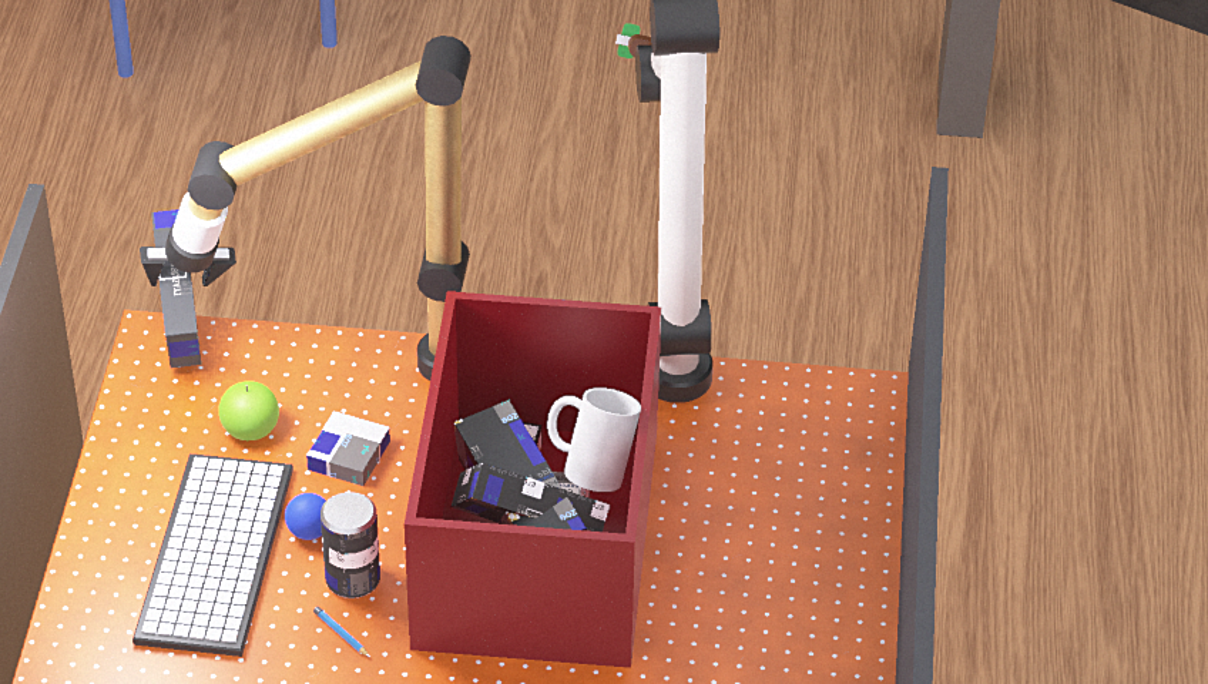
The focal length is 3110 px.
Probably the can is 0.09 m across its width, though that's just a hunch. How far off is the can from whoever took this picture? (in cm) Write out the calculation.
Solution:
Physical size ≈ 6.5 cm
Endpoints: (322, 546), (377, 543)
Size in the image = √((377 − 322)² + (546 − 543)²) = 55 px
Distance from the camera = focal length × physical size ÷ size in the image = 3110 × 6.5 ÷ 55 = 367.5 cm
